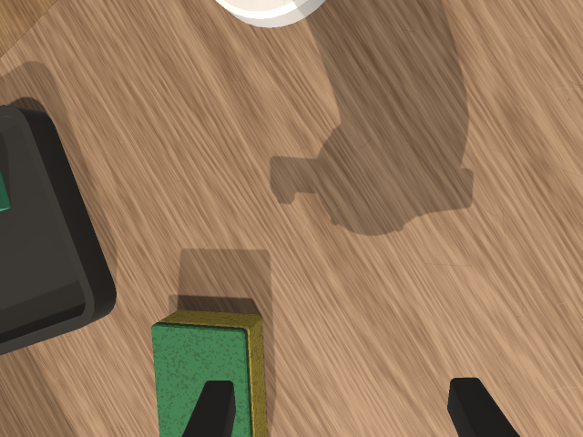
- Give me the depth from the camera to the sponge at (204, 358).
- 272 mm
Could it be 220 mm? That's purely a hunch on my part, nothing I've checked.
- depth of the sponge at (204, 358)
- 272 mm
